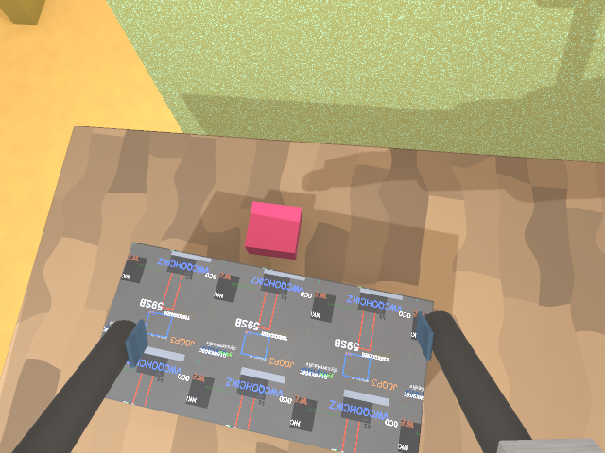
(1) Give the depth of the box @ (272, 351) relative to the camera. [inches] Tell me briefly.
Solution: Along the camera's viewing axis, the box @ (272, 351) is 8.8 inches out.
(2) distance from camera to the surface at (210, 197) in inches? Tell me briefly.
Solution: Seen from the camera, the surface at (210, 197) lies at a depth of 13.3 inches.
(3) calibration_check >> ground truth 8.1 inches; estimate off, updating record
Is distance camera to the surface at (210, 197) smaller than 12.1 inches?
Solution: Yes.
